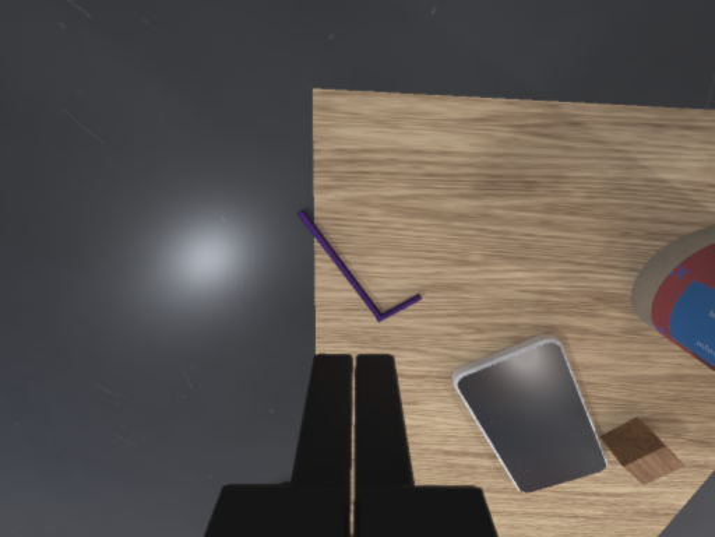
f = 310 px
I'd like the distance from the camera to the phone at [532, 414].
about 22.4 cm
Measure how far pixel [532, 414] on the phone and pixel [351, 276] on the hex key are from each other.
about 17.2 cm
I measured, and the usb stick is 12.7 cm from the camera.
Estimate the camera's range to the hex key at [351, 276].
about 18.3 cm
